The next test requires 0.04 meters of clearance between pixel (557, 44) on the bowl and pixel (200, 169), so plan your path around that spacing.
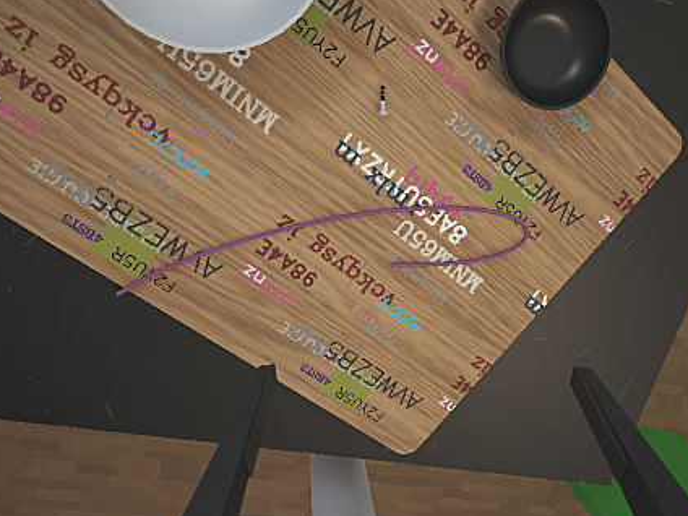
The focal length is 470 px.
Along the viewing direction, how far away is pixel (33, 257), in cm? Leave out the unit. 37.5
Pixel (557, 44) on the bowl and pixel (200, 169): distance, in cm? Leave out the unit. 29.9
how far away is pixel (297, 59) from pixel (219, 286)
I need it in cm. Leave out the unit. 19.2
